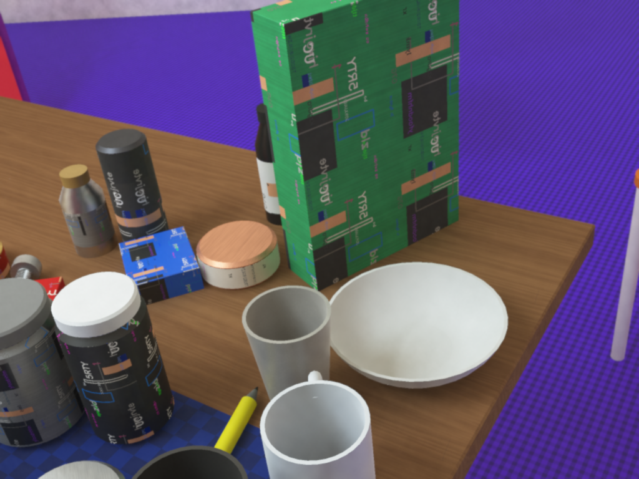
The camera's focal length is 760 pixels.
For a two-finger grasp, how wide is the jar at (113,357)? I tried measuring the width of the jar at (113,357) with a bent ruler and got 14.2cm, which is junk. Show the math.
Distance from the camera ≈ 59.3 cm
Opposite edges: (70, 372), (156, 343)
Apparent size = √((156 − 70)² + (372 − 343)²) = 91 px
Physical size = distance from the camera × apparent size / focal length = 59.3 × 91 / 760 = 7.1 cm
